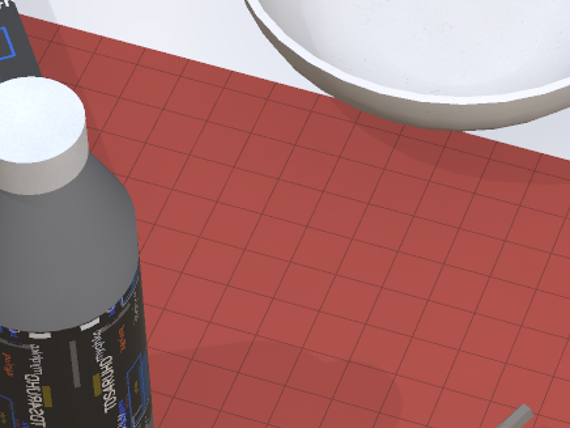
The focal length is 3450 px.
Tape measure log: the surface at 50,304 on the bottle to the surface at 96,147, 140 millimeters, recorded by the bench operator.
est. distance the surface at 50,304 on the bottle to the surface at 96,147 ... 140 millimeters
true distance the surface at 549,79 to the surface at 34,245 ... 199 millimeters
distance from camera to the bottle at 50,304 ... 772 millimeters
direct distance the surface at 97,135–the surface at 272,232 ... 57 millimeters
